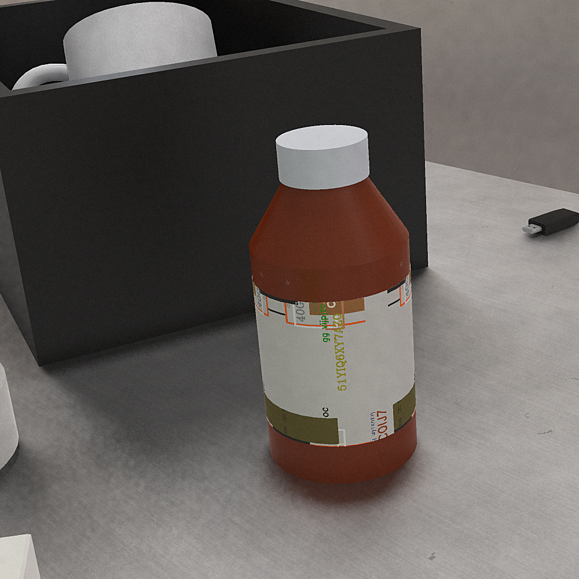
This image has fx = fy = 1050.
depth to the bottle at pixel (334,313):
33.7 cm
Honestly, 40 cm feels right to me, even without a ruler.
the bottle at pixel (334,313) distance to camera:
33.7 cm
